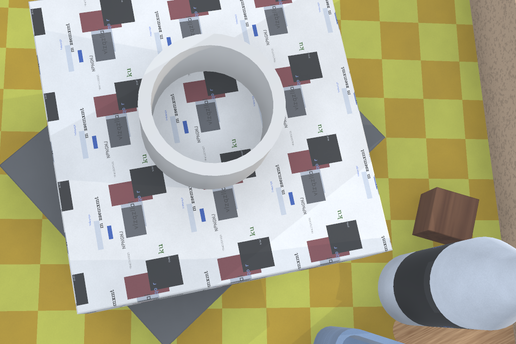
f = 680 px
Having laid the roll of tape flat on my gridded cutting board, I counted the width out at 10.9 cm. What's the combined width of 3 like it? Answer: 32.7 cm
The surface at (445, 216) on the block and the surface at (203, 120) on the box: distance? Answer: Approximately 26.5 cm
